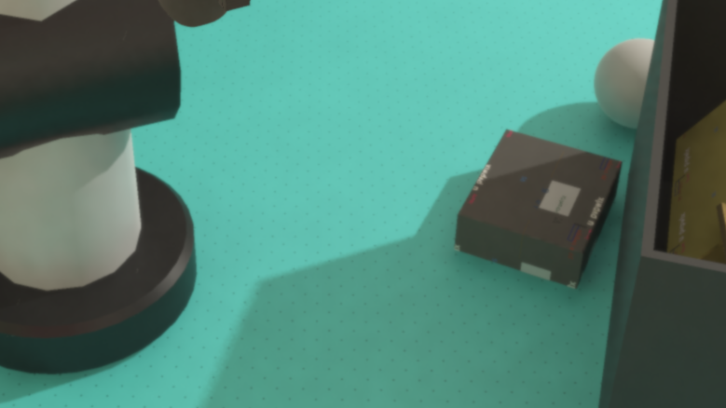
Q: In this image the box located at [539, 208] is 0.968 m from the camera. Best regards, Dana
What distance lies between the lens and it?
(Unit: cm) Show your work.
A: Distance from the camera = 96.8 cm (as stated)
There's nothing to calculate: the depth is 96.8 cm.
